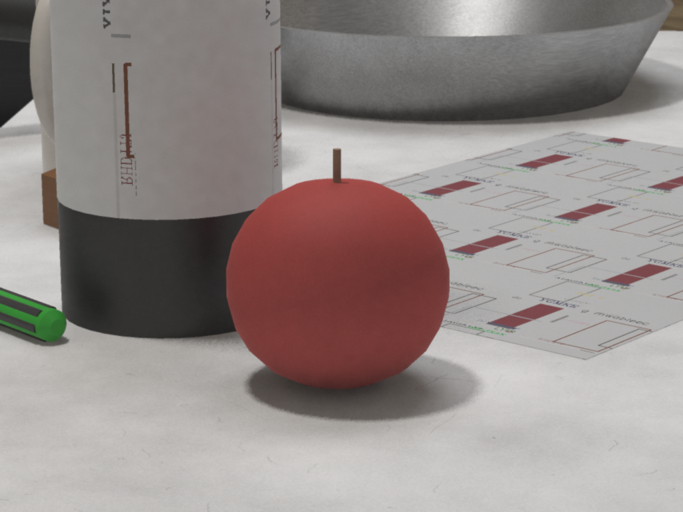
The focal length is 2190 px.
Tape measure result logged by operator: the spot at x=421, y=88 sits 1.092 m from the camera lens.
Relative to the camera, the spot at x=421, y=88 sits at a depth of 1.092 m.
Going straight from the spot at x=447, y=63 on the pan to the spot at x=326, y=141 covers 0.074 m.
